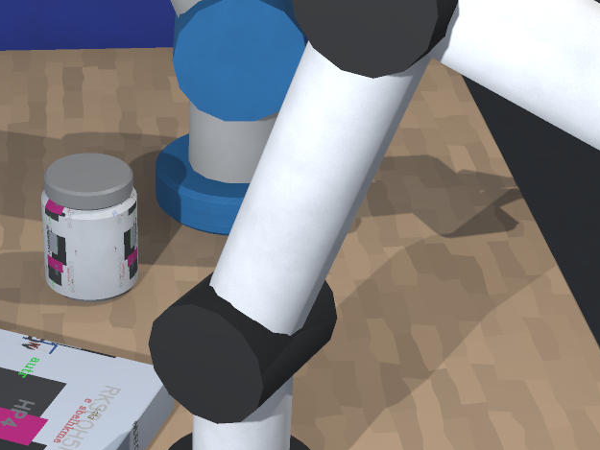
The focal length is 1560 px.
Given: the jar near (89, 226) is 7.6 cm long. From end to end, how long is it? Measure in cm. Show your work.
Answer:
Real span = 7.6 cm (from the question)
Answer: 7.6 cm
